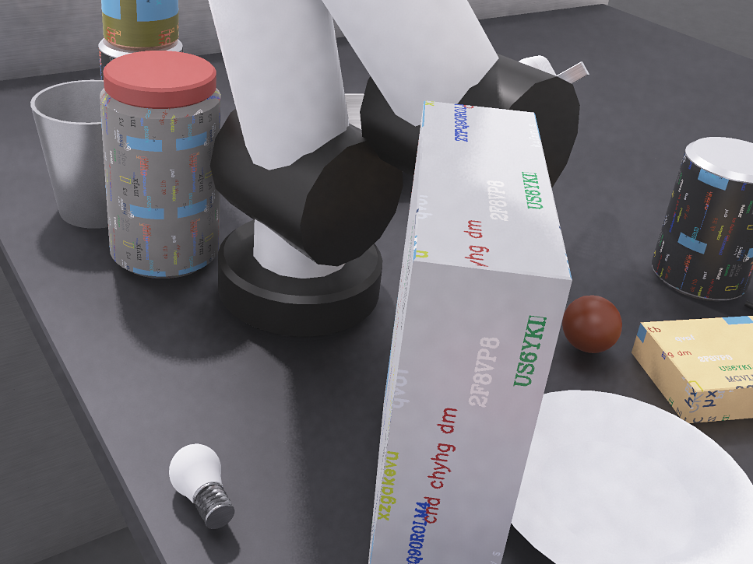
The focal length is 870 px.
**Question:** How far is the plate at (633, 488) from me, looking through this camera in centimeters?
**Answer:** ~49.4 centimeters

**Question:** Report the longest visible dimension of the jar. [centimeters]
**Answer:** ~16.6 centimeters

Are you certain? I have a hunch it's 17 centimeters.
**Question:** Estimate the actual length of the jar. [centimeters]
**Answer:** ~16.6 centimeters

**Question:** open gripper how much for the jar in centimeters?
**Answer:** ~7.4 centimeters

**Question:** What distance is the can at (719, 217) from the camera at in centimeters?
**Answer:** ~63.7 centimeters

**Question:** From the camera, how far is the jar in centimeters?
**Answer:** ~59.4 centimeters

